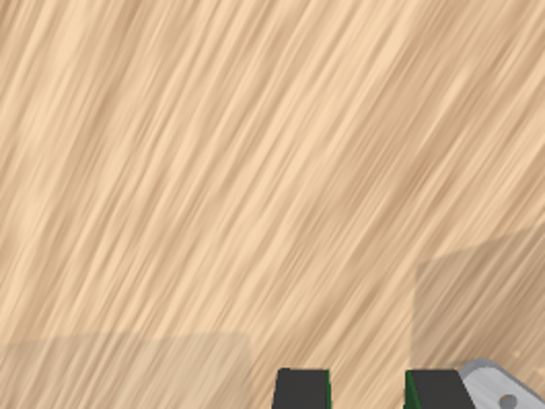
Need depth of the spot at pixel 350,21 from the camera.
0.111 metres
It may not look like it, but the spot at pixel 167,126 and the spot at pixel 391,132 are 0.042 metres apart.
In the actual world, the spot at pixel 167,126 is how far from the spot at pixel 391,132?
0.042 metres
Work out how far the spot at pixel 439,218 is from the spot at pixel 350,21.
0.041 metres
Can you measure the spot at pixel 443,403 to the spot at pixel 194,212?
0.058 metres
